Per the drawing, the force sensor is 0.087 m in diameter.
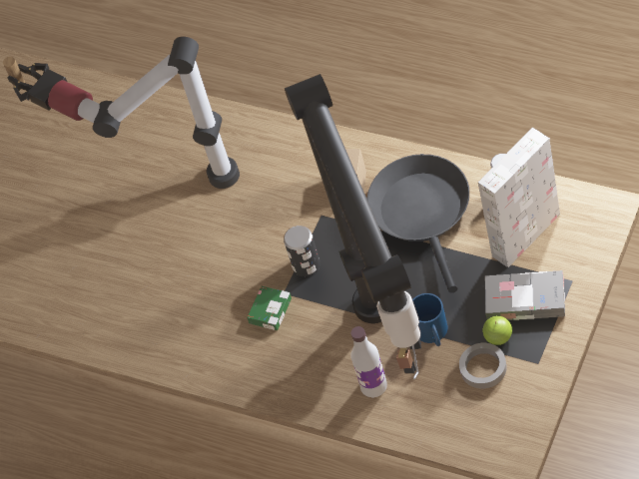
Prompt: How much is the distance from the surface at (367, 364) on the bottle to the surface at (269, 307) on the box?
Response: 0.36 m

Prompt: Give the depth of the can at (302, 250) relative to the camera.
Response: 5.19 m

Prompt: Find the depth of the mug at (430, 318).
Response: 5.16 m

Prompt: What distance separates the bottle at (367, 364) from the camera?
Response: 4.96 m

